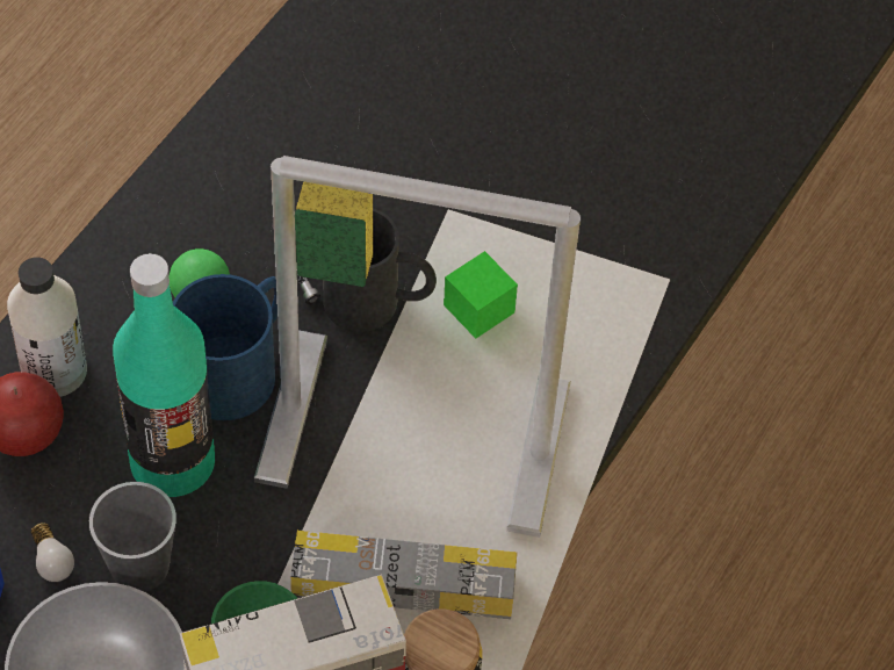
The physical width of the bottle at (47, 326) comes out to 0.06 meters.
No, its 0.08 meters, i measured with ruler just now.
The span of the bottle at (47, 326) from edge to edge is 0.08 meters.
